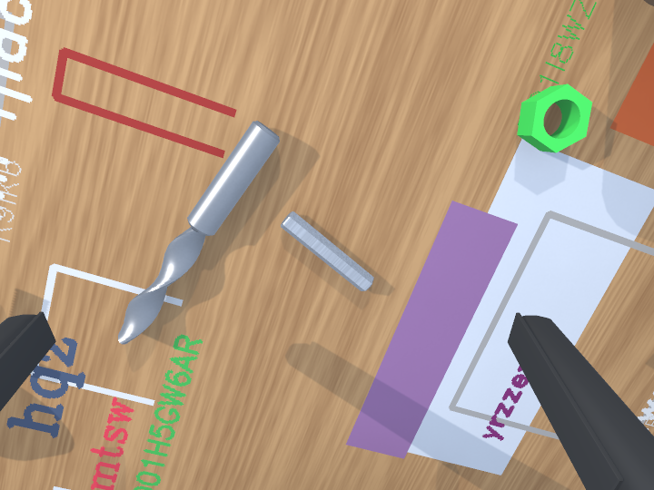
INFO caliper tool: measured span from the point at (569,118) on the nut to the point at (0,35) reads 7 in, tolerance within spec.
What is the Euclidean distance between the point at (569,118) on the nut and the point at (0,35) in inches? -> 7 in
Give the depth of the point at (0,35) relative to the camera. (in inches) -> 5 in
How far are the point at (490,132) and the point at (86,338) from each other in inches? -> 6 in
